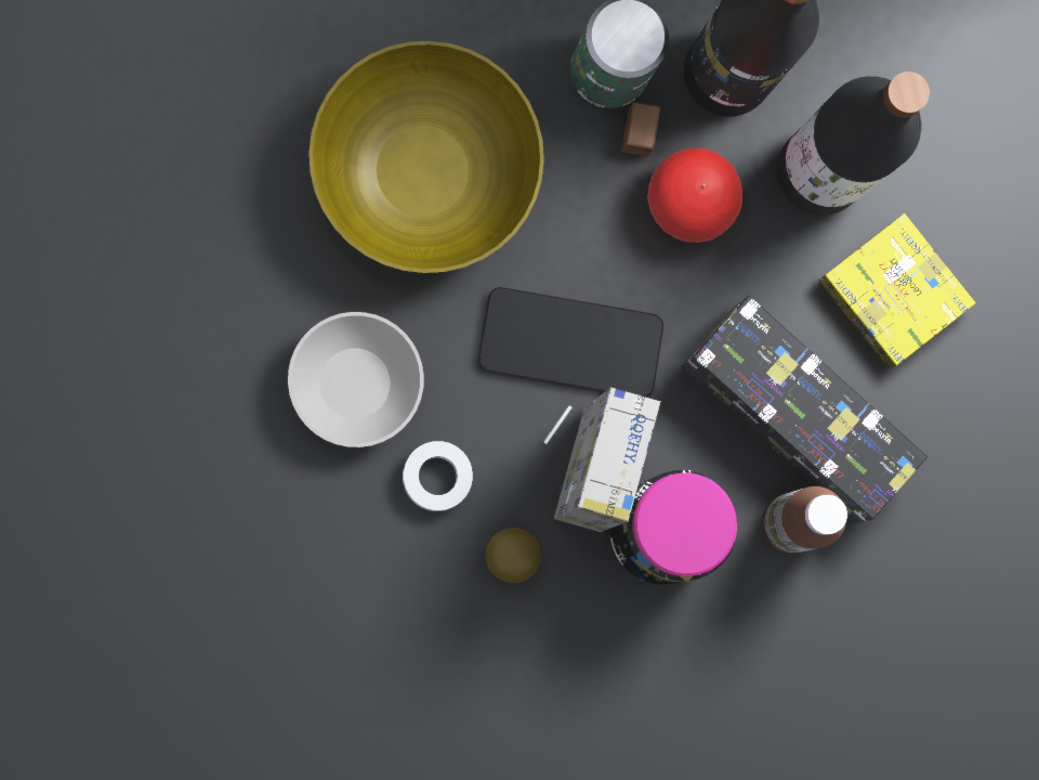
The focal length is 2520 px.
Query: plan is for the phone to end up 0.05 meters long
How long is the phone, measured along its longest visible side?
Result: Roughly 0.15 meters
